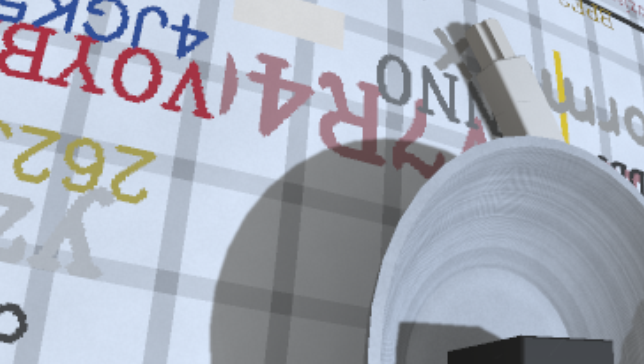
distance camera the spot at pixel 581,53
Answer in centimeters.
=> 26 centimeters
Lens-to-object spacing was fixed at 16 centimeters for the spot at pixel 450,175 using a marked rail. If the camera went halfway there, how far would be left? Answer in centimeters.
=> 8 centimeters
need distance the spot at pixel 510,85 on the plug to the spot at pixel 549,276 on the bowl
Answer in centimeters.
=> 6 centimeters
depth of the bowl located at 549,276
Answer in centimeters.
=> 20 centimeters
